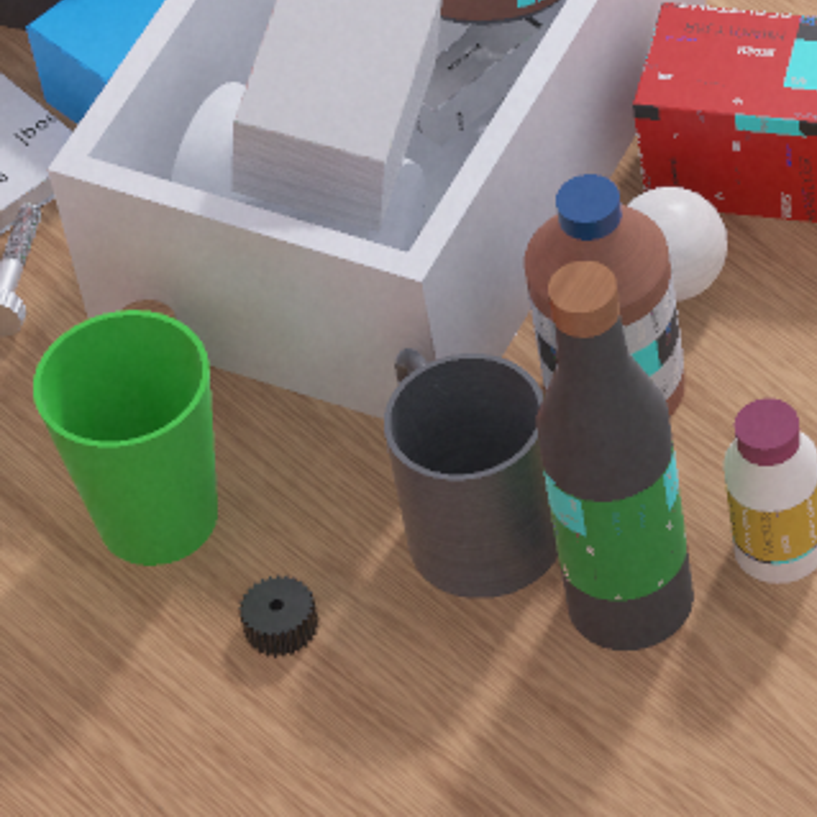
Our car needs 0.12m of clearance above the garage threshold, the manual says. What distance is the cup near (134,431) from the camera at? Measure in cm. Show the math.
Actual size ≈ 7.2 cm
Opposite edges: (55, 443), (211, 433)
Size in pixels = √((211 - 55)² + (443 - 433)²) = 156 px
Focal length ≈ 5080 px
Depth = focal length × actual size / size in pixels = 5080 × 7.2 / 156 = 234.5 cm
